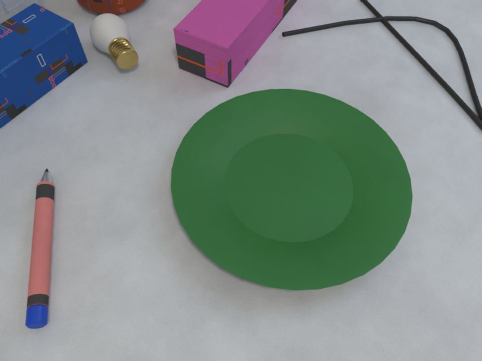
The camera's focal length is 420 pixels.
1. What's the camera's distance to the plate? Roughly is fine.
10 inches
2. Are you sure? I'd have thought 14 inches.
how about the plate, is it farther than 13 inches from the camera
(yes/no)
No
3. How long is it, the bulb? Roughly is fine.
2 inches
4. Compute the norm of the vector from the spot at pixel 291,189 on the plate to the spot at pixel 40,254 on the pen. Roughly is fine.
6 inches
